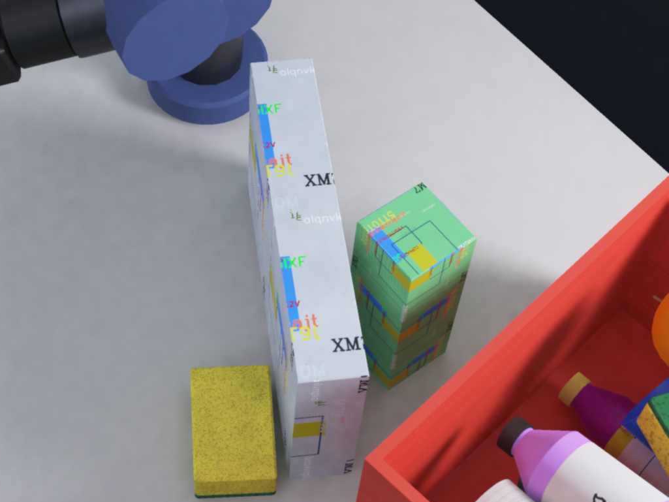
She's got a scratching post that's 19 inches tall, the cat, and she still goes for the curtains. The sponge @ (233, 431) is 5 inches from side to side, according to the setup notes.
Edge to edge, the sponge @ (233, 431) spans 5 inches.
